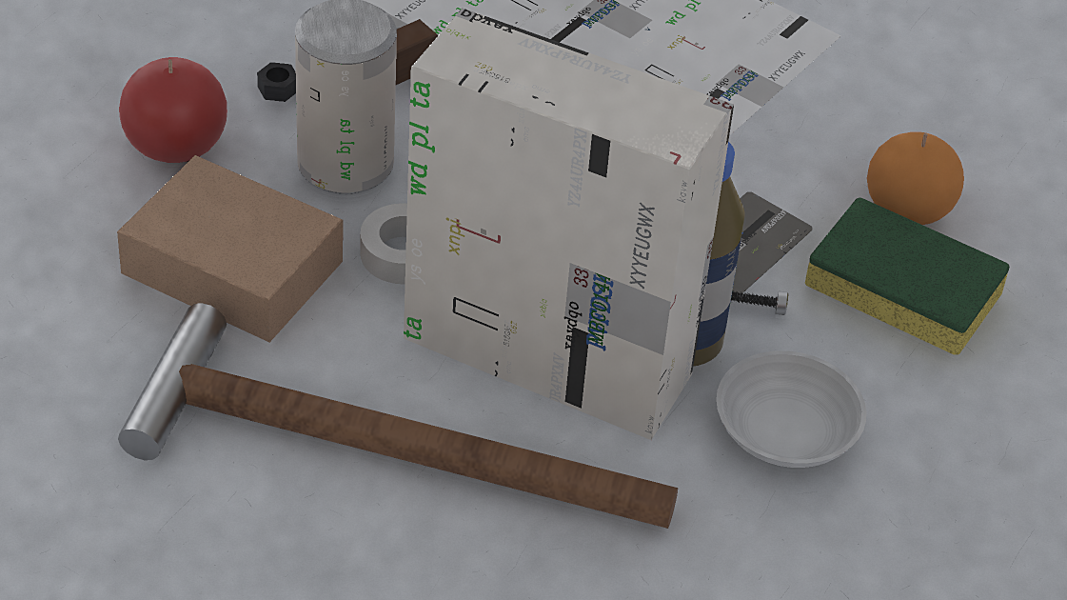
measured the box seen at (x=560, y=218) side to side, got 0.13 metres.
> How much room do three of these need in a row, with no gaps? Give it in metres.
That would be 0.39 metres.
